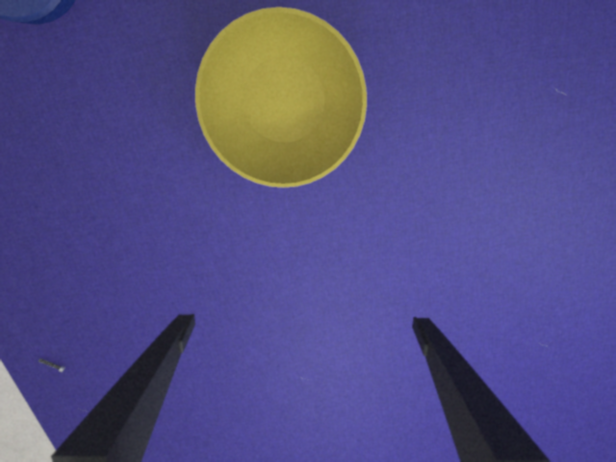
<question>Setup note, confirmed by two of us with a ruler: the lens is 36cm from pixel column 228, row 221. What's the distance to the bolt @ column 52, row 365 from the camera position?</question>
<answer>41.8cm.</answer>
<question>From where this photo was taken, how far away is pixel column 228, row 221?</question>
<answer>36cm.</answer>
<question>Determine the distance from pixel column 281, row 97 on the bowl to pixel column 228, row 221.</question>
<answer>12cm.</answer>
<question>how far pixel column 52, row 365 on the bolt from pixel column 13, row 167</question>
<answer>21.4cm.</answer>
